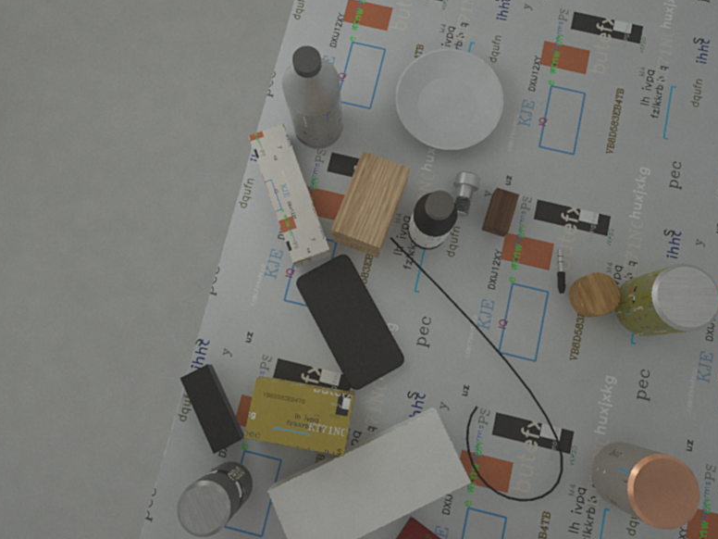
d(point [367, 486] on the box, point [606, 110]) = 57 cm
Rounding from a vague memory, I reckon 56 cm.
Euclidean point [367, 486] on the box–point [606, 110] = 57 cm
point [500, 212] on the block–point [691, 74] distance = 34 cm
